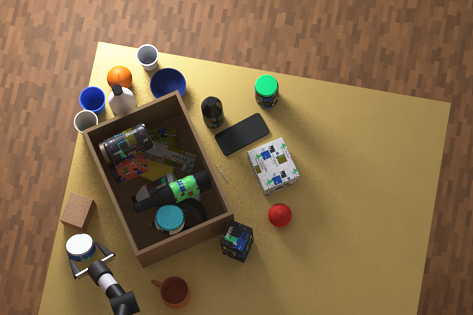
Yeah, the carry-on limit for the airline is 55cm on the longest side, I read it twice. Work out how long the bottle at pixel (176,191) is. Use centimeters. 23
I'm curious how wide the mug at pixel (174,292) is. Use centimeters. 9
